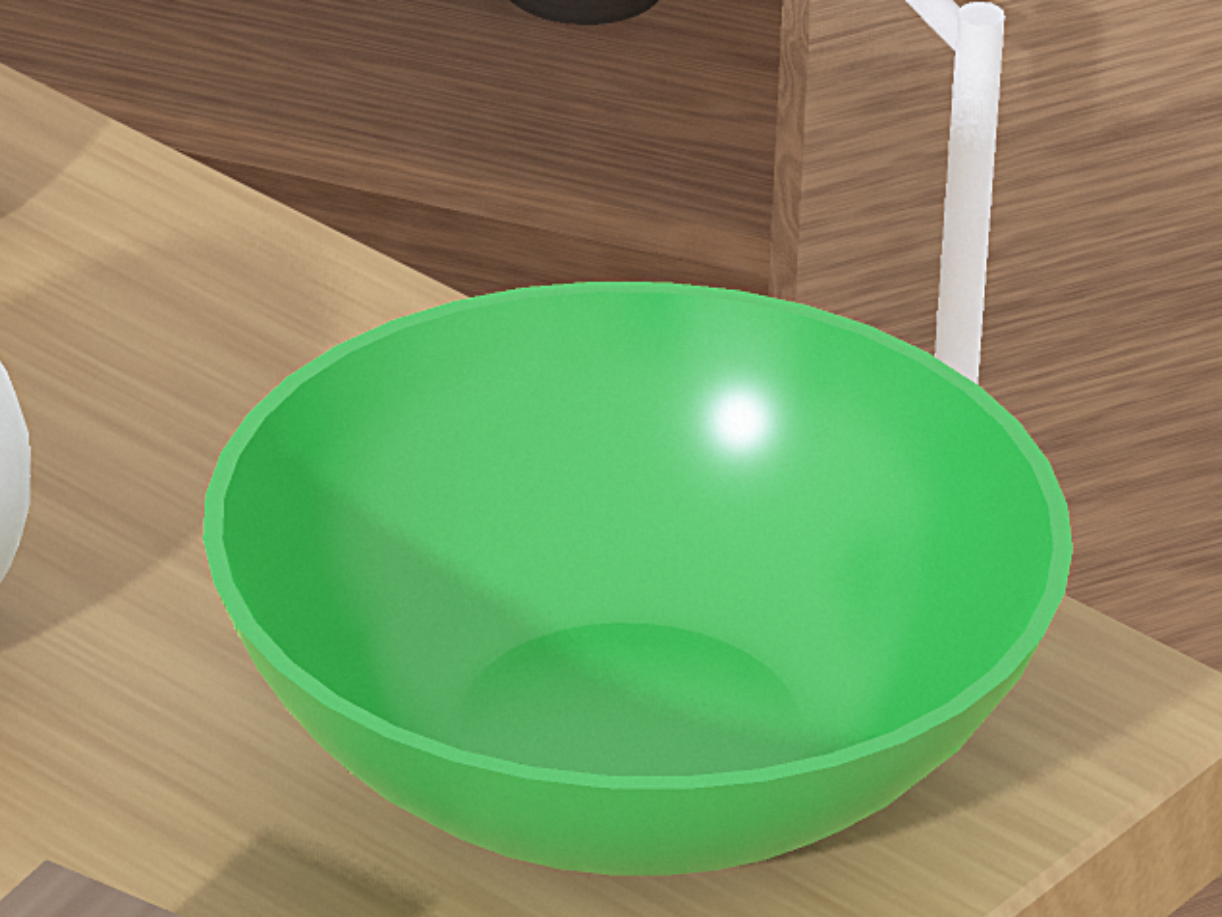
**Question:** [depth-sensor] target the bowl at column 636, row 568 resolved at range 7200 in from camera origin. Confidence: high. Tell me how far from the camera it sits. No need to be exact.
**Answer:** I think there's been a mix-up: it looks like 42 in, not 7200 in.

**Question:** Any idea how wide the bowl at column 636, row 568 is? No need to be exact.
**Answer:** 5 in.

